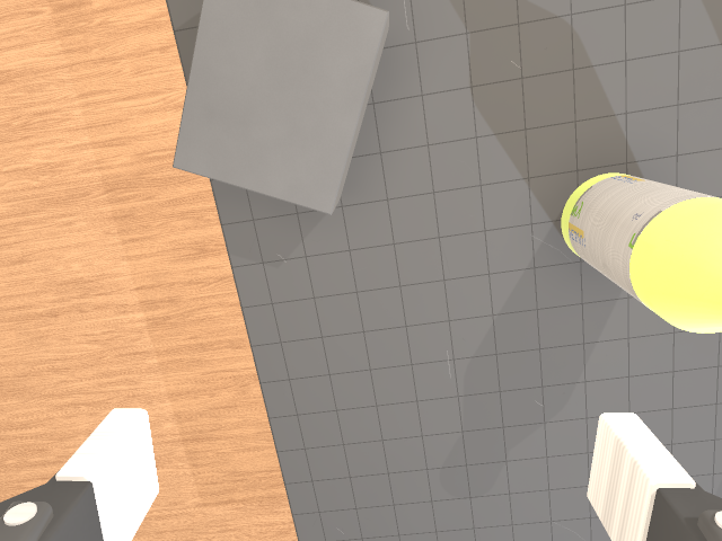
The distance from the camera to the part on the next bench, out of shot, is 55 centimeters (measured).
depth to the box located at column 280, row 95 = 28.3 centimeters
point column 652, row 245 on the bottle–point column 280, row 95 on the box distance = 20.6 centimeters
